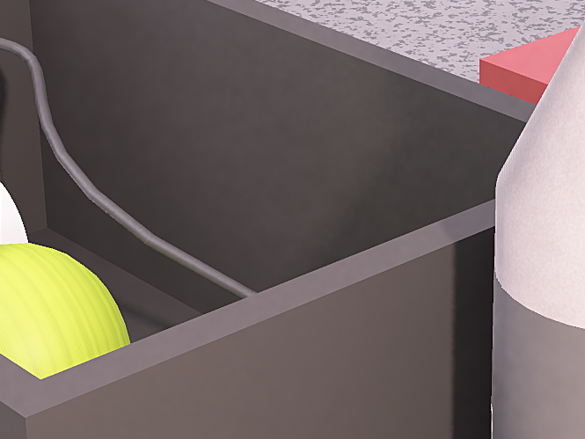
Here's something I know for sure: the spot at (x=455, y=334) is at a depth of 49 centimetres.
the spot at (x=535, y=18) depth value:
96.7 centimetres
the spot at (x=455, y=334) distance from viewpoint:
49 centimetres
